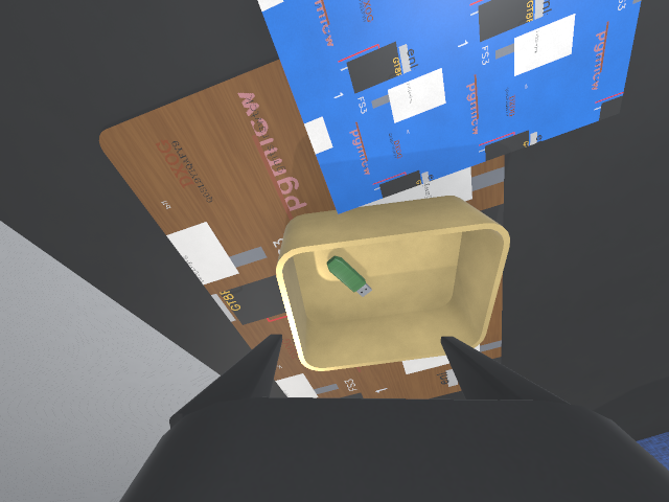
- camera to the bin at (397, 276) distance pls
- Seen from the camera, the bin at (397, 276) lies at a depth of 25.7 cm.
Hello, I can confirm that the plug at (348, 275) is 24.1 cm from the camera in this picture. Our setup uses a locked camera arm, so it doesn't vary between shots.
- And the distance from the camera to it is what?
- The depth at the plug at (348, 275) is 24.1 cm.
